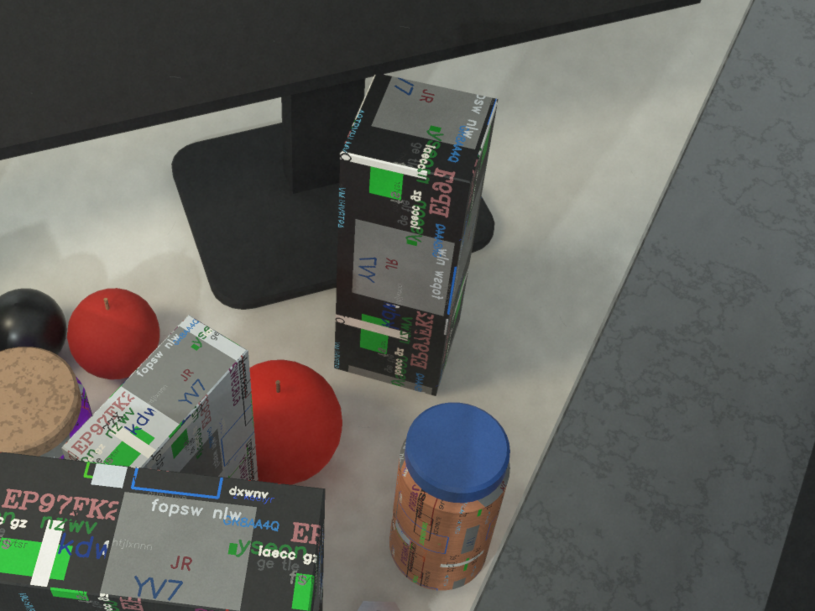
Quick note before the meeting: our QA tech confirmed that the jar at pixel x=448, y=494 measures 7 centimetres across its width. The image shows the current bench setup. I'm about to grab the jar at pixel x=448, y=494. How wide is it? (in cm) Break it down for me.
Real span ≈ 7.0 cm (from the question)
There's nothing to calculate: the width is 7.0 cm.
